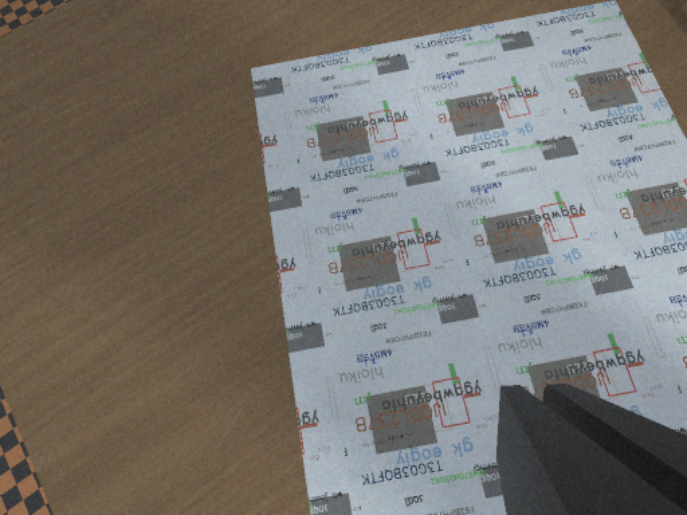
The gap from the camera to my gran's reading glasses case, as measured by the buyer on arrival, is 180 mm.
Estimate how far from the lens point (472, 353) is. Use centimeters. 19.2
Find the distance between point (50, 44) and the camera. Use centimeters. 26.4
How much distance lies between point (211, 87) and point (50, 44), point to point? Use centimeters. 10.8
